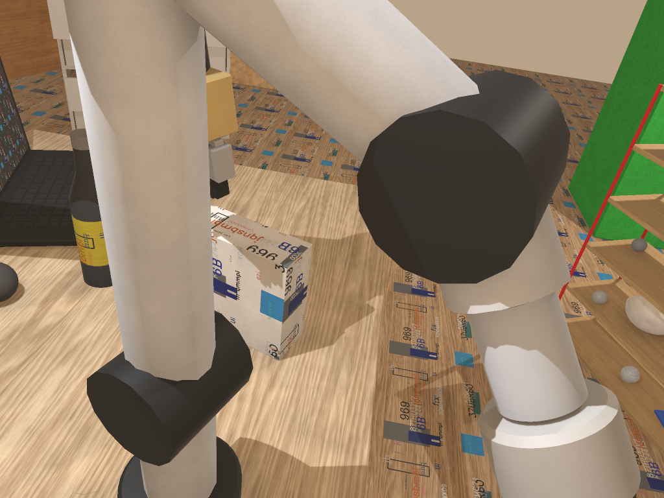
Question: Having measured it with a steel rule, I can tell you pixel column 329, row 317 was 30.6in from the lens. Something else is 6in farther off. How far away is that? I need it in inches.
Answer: 36.6

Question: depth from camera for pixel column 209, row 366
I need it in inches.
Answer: 15.9

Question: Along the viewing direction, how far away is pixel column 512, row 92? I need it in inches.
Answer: 10.4

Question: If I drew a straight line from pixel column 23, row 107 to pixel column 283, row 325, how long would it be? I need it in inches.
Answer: 108.6

